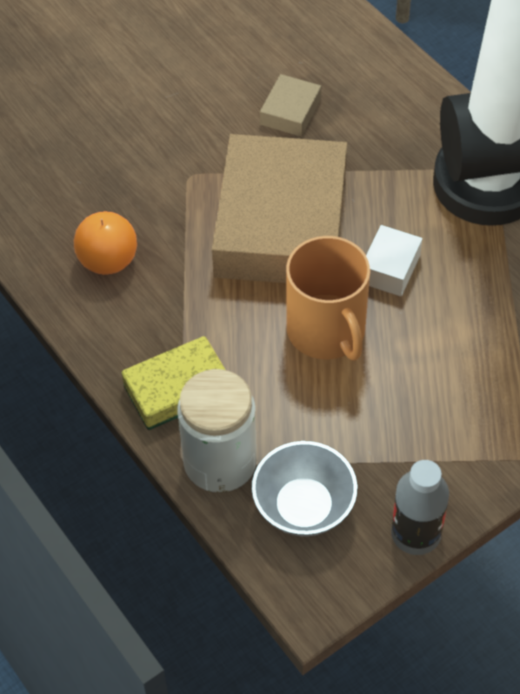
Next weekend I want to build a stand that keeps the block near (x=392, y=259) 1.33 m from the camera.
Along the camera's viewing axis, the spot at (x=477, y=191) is 1.74 m out.
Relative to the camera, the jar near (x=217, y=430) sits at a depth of 1.45 m.
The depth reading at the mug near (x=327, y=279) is 1.67 m.
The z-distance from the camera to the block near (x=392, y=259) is 1.69 m.
